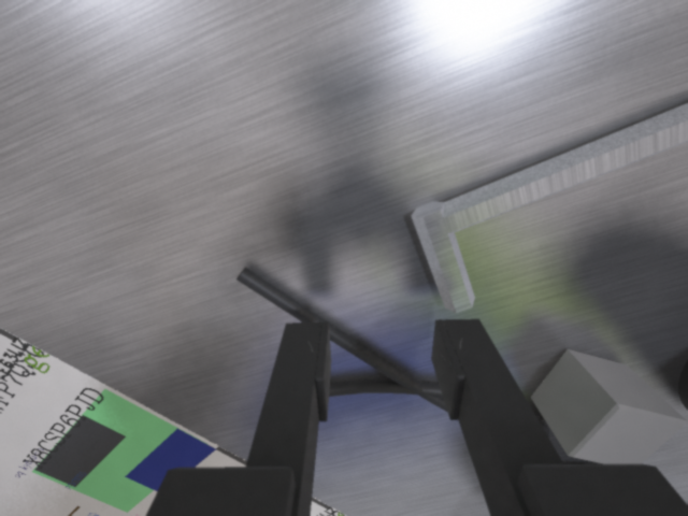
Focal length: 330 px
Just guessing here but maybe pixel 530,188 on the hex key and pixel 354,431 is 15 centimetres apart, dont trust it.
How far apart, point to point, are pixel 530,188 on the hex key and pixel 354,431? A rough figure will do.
roughly 12 centimetres

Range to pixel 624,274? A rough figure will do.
roughly 11 centimetres

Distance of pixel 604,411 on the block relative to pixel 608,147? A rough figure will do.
roughly 8 centimetres

